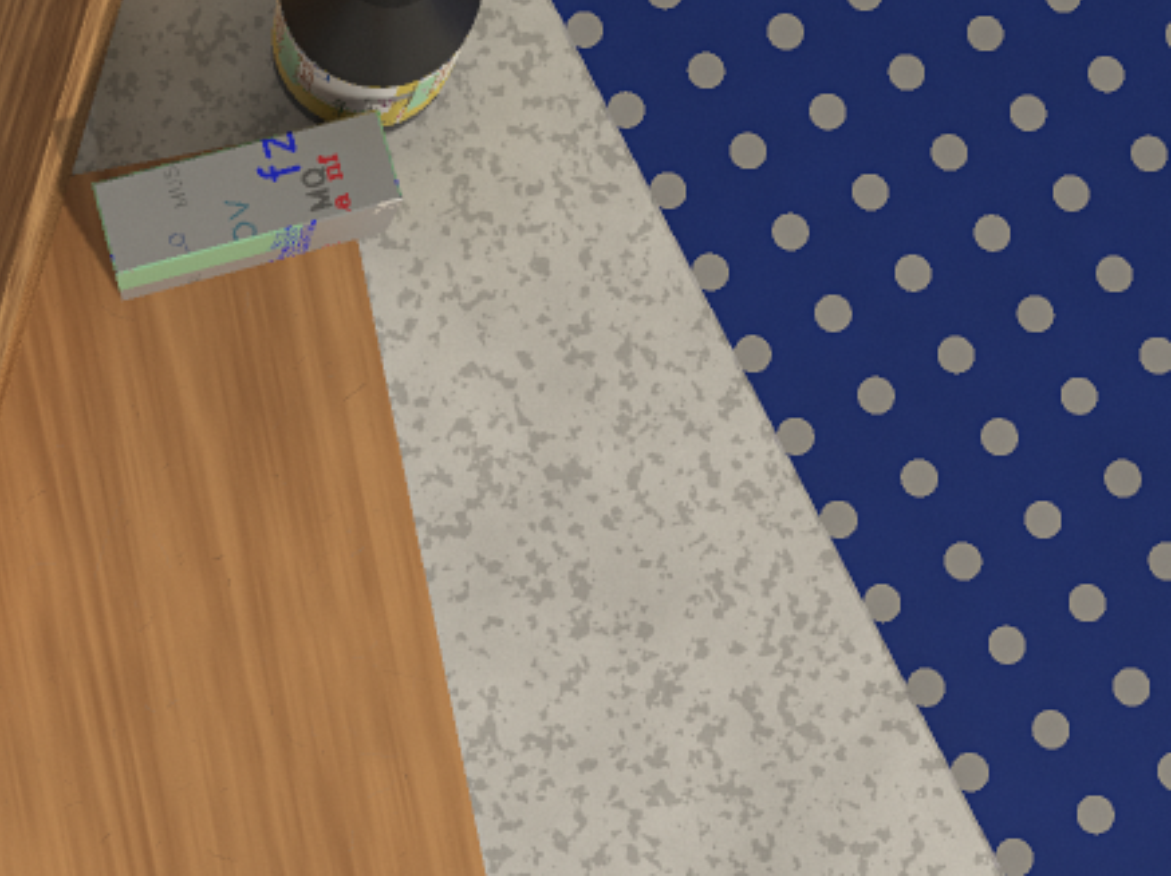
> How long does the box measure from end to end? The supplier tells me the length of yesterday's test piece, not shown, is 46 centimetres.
Roughly 8.5 centimetres at its longest.
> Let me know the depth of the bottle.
Close to 70.6 centimetres.
